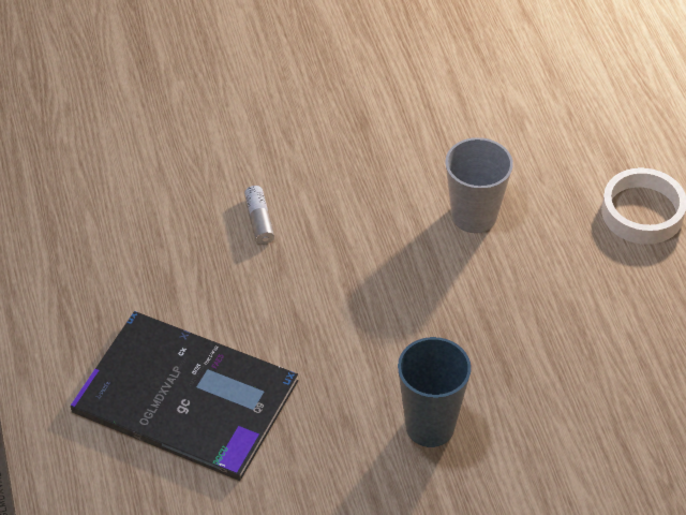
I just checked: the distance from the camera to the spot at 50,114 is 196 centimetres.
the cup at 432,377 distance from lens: 166 centimetres.
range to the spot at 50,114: 196 centimetres.
